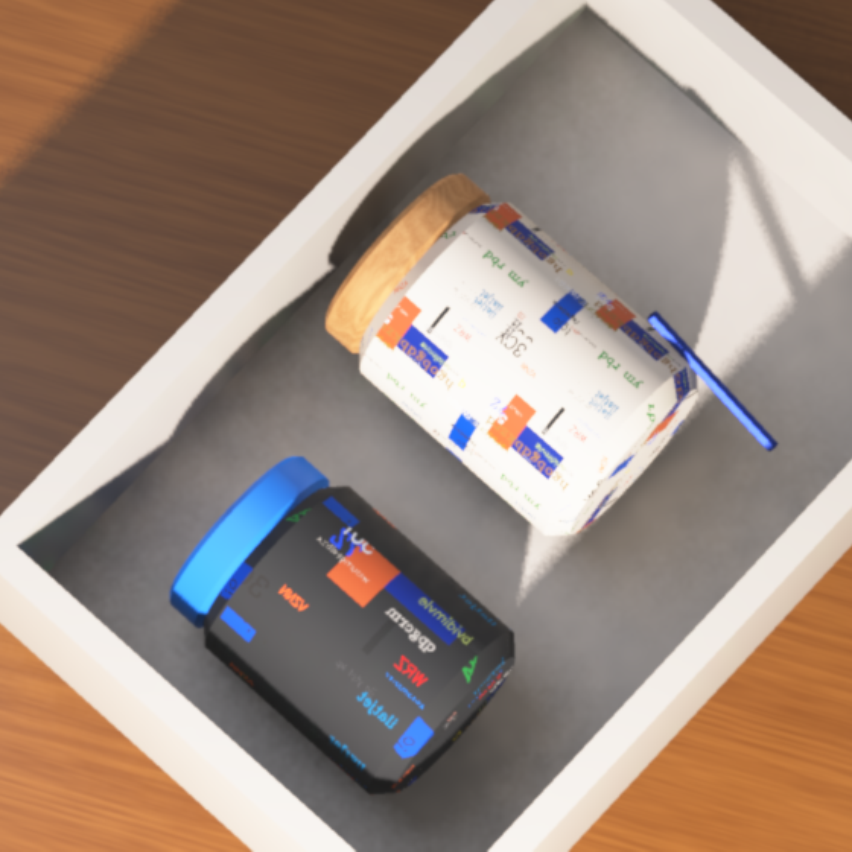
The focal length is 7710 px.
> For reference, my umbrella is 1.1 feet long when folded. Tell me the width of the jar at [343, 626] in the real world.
0.2 feet
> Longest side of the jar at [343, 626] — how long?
0.3 feet
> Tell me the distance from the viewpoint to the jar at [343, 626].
8.1 feet
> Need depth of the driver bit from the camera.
8.3 feet
